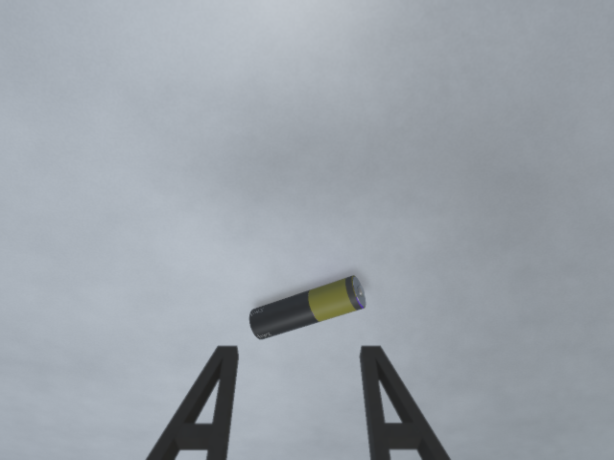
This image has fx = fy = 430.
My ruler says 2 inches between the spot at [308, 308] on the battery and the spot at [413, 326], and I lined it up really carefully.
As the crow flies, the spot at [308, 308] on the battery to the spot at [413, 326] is 2 inches.
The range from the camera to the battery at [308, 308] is 6 inches.
